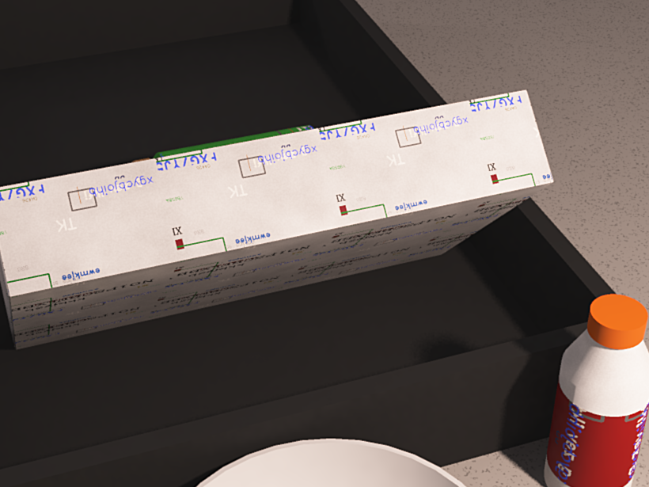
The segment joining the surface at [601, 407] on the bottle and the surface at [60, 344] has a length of 36.1cm.
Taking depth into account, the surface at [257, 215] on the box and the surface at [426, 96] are 31.7cm apart.
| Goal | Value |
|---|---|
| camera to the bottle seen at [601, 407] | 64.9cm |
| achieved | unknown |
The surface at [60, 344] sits 79.3cm from the camera.
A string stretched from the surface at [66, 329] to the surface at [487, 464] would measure 27.6cm.
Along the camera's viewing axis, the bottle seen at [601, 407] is 63.4cm out.
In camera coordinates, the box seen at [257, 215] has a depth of 63.9cm.
